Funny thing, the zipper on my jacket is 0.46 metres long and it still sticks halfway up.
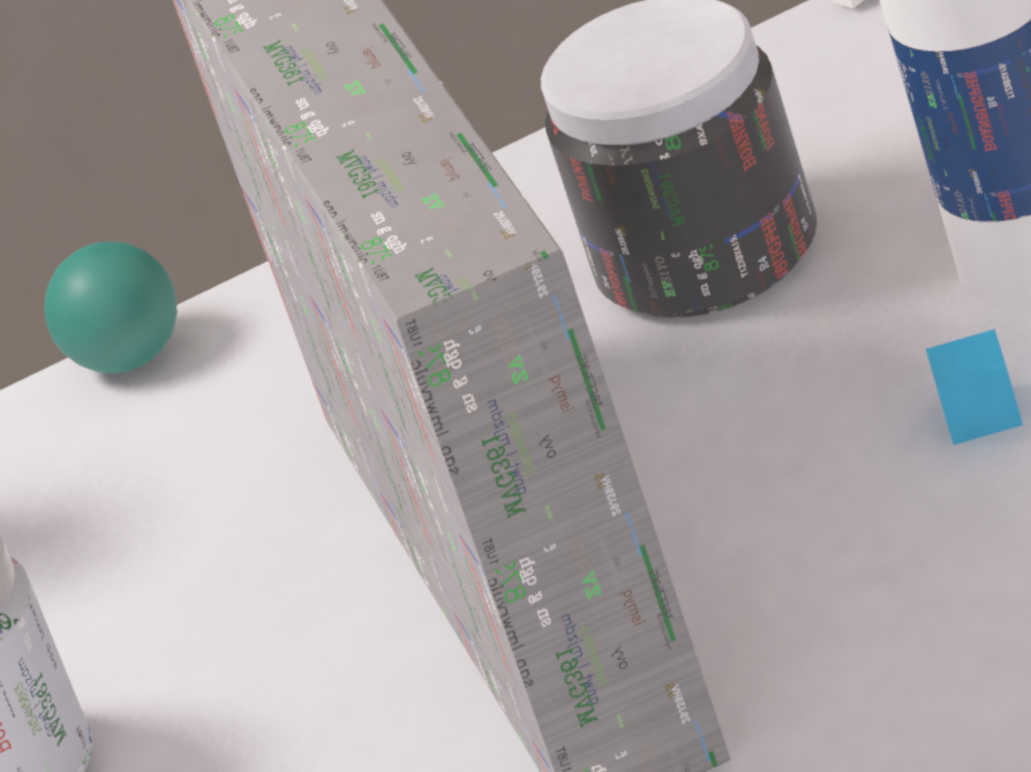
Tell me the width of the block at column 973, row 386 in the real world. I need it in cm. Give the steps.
Distance from the camera ≈ 211.4 cm
Edges: (939, 397), (1009, 376)
Apparent size = √((1009 − 939)² + (397 − 376)²) = 73 px
Focal length ≈ 5960 px
Real size = distance from the camera × apparent size ÷ focal length = 211.4 × 73 ÷ 5960 = 2.6 cm
